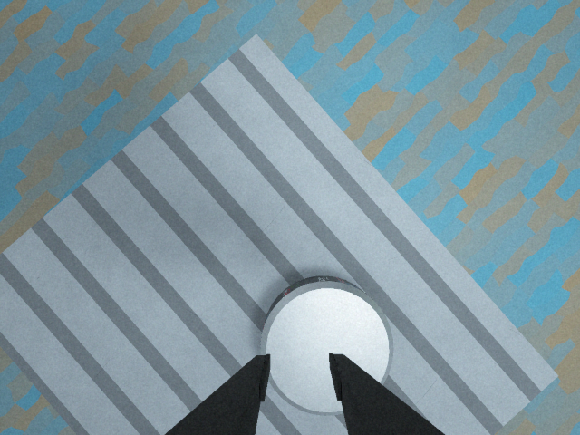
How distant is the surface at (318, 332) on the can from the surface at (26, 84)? 270 millimetres
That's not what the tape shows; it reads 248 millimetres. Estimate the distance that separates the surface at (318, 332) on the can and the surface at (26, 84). 248 millimetres
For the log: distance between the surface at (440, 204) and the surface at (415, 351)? 99 millimetres
